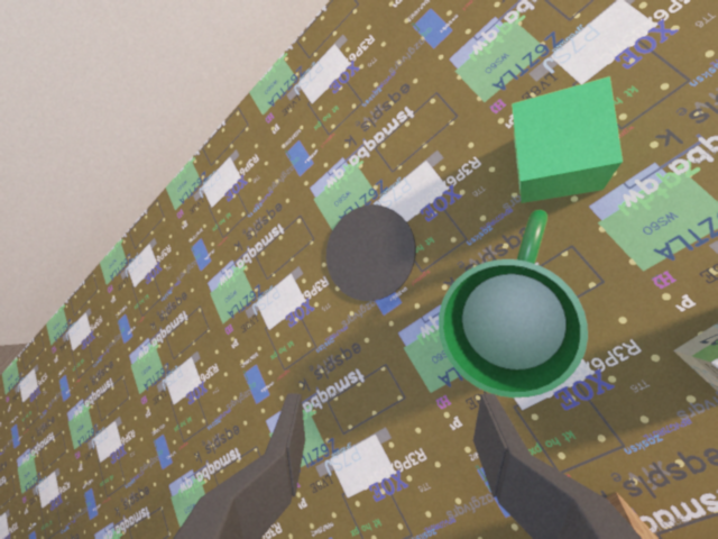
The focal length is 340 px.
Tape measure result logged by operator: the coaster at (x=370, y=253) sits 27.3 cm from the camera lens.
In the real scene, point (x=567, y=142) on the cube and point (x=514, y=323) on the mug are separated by 11.2 cm, point to point.
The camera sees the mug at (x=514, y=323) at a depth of 22.3 cm.
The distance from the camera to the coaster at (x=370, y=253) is 27.3 cm.
